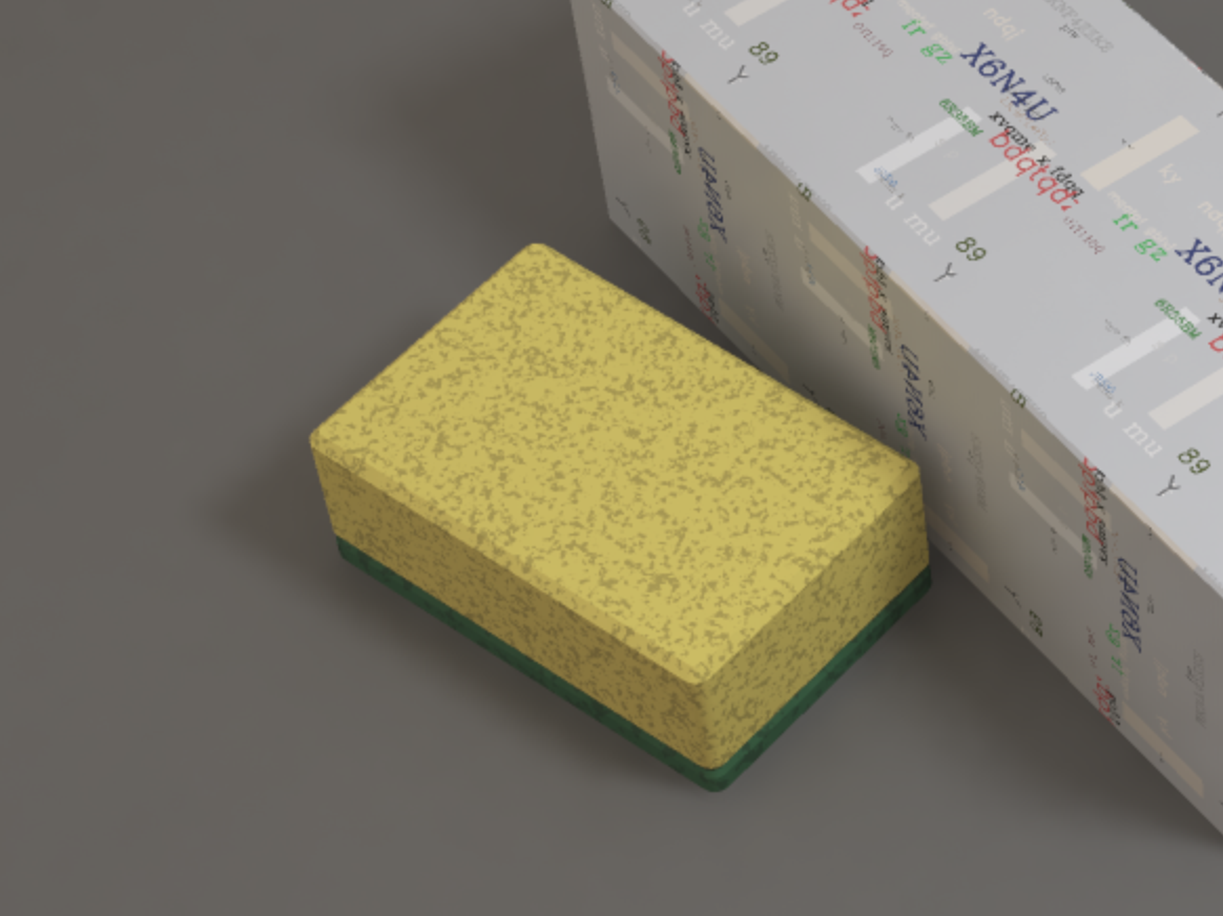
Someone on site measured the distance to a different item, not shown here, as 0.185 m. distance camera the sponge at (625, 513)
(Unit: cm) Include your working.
True span ≈ 6.8 cm
Endpoints: (519, 669), (722, 352)
Span in pixels = sqrt((722 - 519)^2 + (669 - 352)^2) = 376 px
Focal length ≈ 4690 px
Depth = focal length * true span / span in pixels = 4690 * 6.8 / 376 = 84.8 cm
